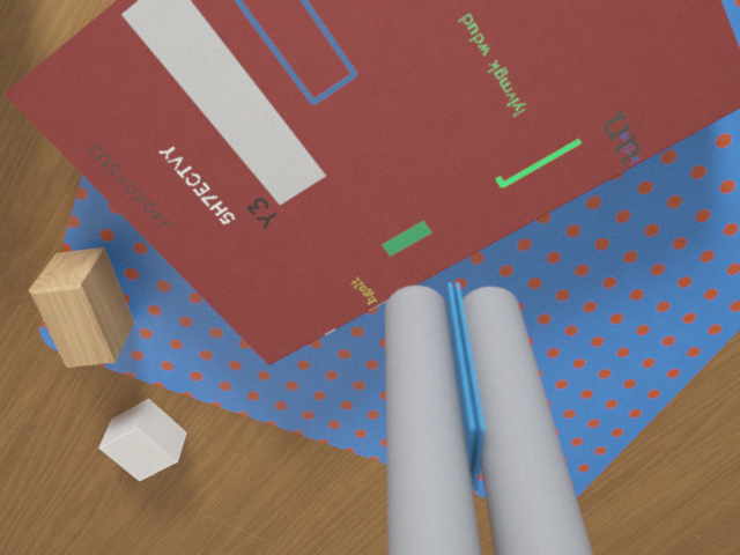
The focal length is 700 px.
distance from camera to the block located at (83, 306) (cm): 25.3
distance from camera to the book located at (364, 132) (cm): 21
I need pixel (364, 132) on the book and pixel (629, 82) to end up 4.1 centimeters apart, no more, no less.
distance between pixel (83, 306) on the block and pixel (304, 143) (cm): 10.6
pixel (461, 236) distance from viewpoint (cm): 22.9
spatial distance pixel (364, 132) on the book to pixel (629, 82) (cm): 7.8
